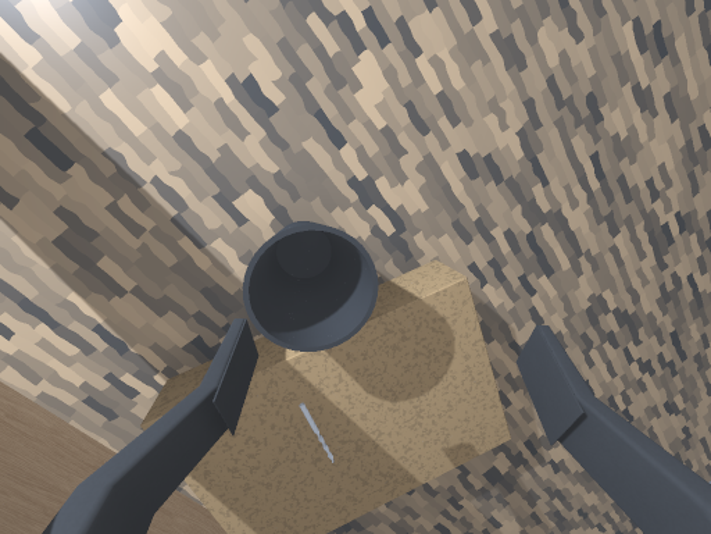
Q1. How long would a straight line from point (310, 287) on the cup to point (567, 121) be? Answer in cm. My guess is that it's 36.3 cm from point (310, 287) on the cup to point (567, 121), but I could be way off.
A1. 27 centimeters

